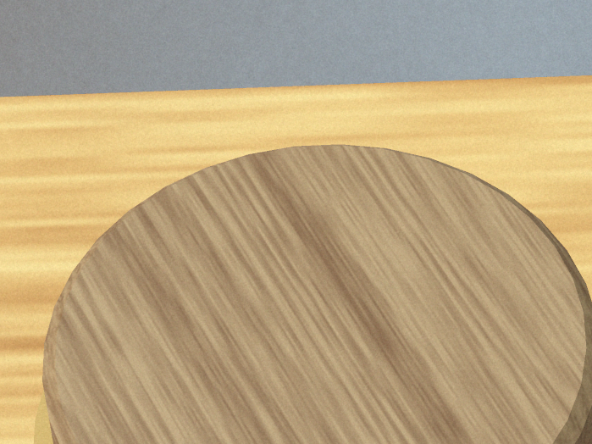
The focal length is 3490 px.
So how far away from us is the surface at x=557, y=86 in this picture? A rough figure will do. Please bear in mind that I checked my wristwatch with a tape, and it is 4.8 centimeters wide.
73 centimeters.

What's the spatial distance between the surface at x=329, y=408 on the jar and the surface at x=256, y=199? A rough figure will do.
About 4 centimeters.

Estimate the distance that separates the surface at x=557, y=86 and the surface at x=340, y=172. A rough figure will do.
It's about 22 centimeters.

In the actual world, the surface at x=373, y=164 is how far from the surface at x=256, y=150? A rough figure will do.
Estimated: 21 centimeters.

